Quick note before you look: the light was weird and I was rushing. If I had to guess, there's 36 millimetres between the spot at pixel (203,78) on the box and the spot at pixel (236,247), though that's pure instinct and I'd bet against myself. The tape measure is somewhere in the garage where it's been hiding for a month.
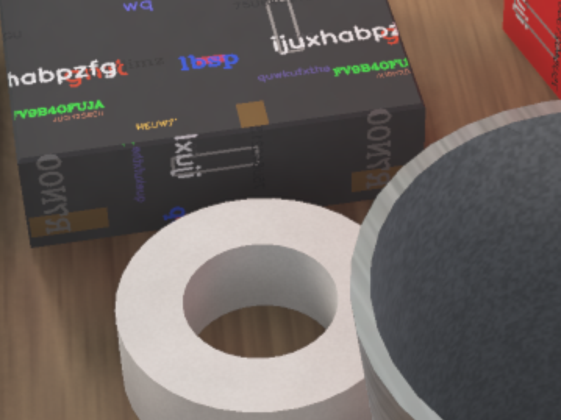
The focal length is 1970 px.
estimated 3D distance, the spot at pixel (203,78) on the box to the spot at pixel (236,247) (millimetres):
46
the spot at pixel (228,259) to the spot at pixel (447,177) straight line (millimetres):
110
